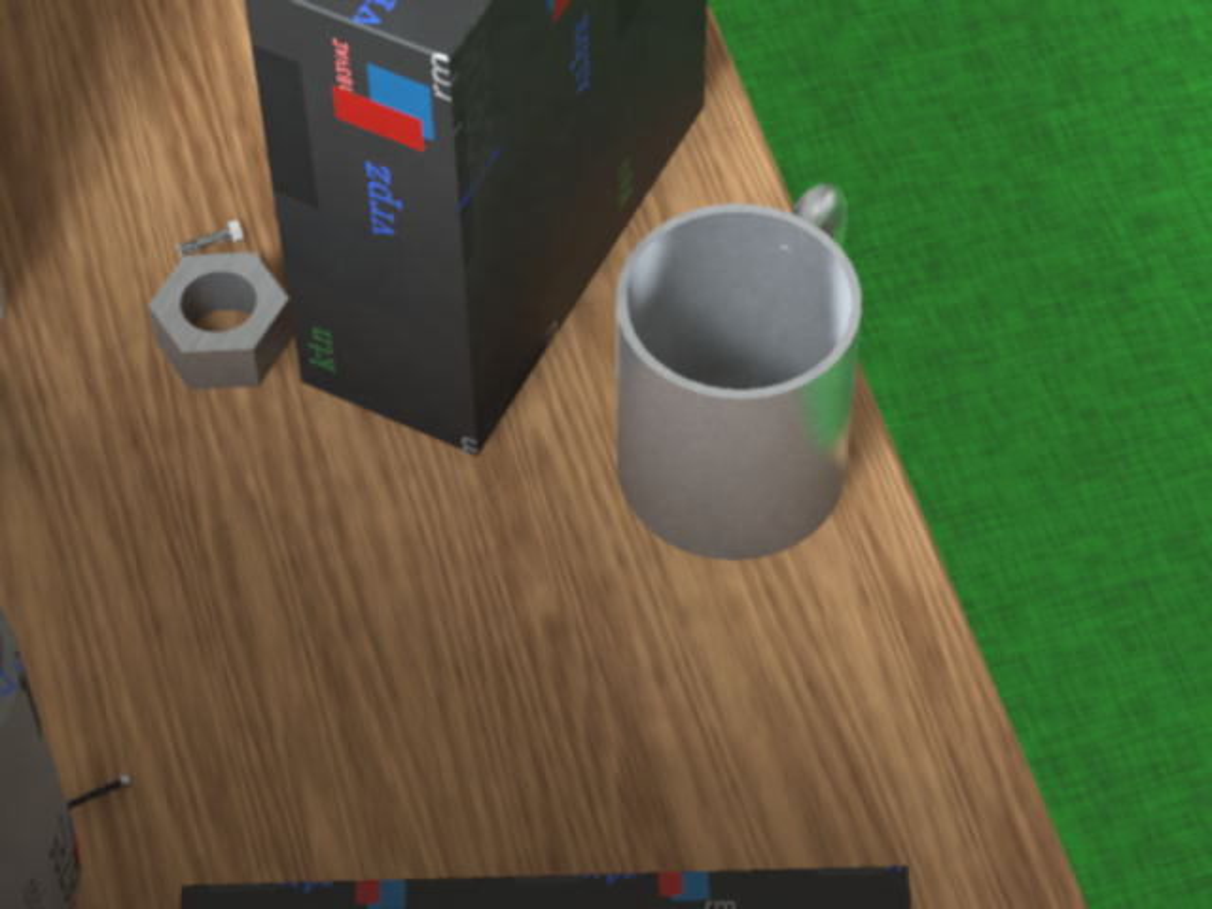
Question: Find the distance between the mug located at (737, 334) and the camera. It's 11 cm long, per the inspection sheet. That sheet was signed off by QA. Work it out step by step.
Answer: Real span: about 11.0 cm (as stated)
Endpoints: (737, 204), (741, 558)
Span in the image = sqrt((741 - 737)^2 + (558 - 204)^2) = 354 px
Focal length: about 3200 px
Depth = focal length * real span / span in the image = 3200 * 11.0 / 354 = 99.4 cm
